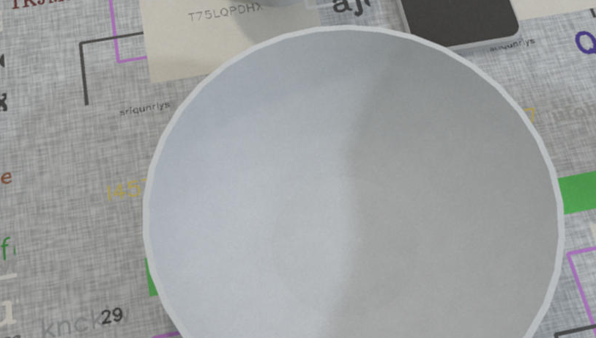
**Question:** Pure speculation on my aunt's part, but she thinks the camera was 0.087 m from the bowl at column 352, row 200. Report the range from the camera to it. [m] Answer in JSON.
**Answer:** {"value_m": 0.408}

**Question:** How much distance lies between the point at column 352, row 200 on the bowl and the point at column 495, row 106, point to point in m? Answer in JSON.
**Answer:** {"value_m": 0.093}

